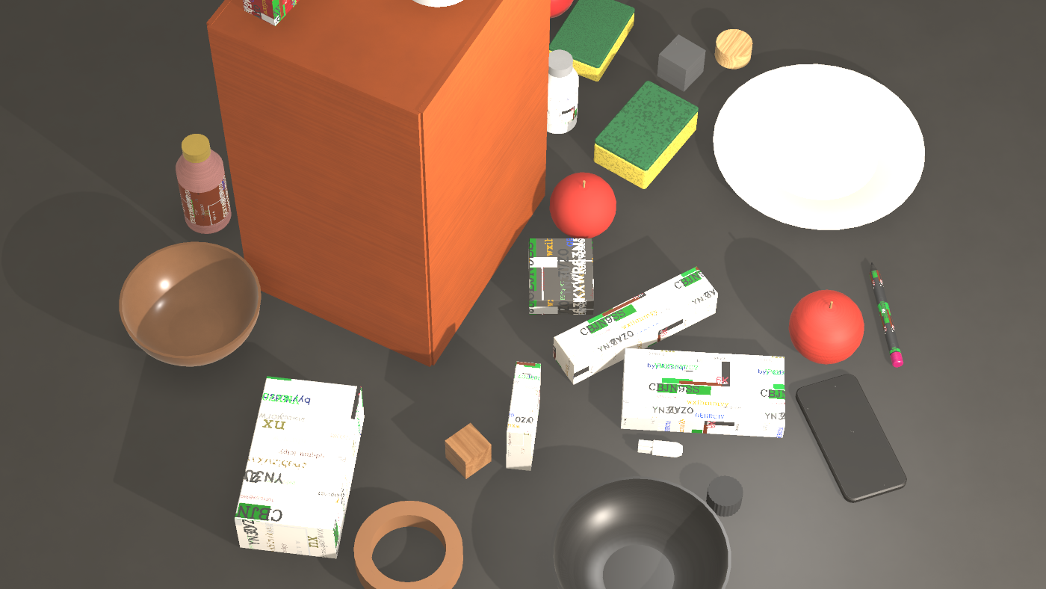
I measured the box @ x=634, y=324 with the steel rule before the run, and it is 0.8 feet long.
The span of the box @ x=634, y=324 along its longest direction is 0.8 feet.
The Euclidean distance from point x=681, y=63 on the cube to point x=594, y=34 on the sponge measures 0.5 feet.
